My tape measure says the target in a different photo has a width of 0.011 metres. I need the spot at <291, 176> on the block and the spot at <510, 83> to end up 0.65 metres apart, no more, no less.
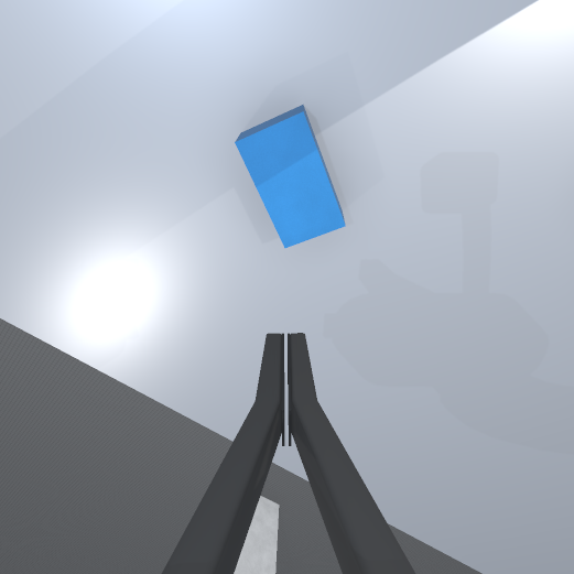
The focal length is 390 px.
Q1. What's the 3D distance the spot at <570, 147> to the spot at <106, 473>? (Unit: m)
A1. Around 2.41 metres, point to point.

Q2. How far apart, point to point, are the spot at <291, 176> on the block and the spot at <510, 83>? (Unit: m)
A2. That's roughly 0.138 metres.

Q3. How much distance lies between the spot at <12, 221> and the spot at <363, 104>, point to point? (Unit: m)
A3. They're about 0.259 metres apart.

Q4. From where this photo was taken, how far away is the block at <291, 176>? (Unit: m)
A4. The camera is 0.236 metres from the block at <291, 176>.

